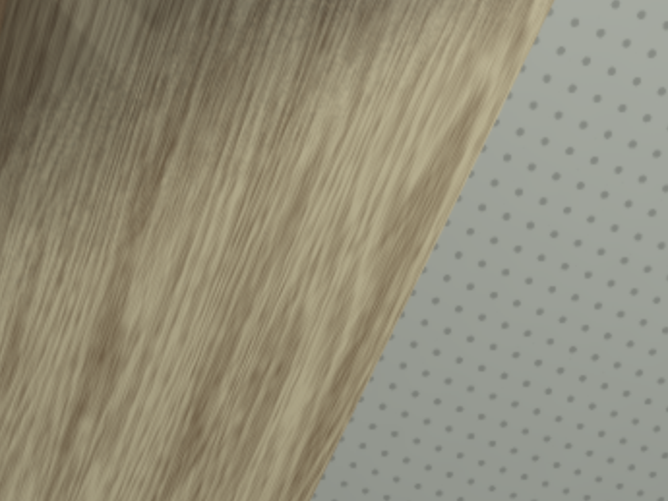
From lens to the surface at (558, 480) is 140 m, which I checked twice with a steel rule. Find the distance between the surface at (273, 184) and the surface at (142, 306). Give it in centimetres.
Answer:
Approximately 9.2 cm.
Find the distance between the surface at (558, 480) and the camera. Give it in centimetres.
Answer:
That 140 m doesn't fit this picture. I'd estimate 140.7 cm.
